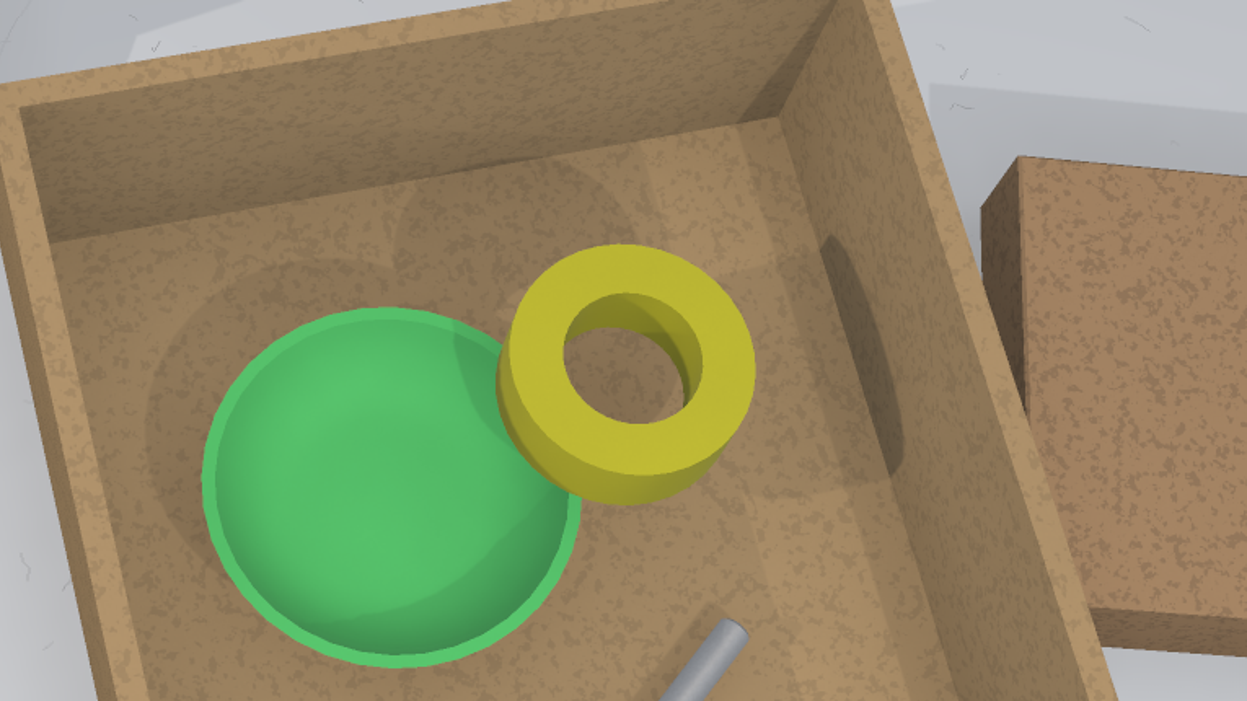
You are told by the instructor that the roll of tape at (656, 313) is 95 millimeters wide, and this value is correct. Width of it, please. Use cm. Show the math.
Physical size = 9.5 cm (given)
Answer: 9.5 cm
